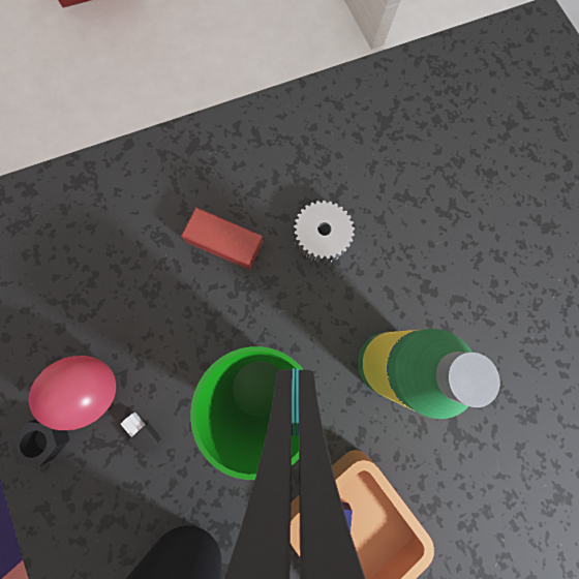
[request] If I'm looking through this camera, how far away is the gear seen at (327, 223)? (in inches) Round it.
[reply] 12 inches.
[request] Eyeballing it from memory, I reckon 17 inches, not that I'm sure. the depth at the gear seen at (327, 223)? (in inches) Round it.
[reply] 12 inches.
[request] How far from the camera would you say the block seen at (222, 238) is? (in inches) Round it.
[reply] 11 inches.
